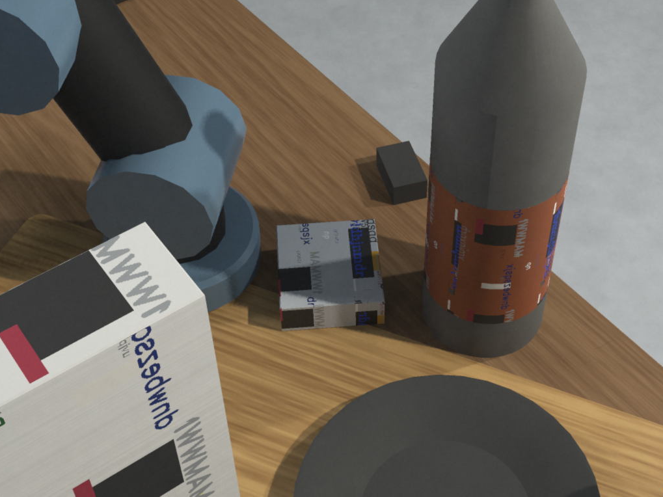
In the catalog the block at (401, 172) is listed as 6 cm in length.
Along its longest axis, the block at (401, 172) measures 6 cm.
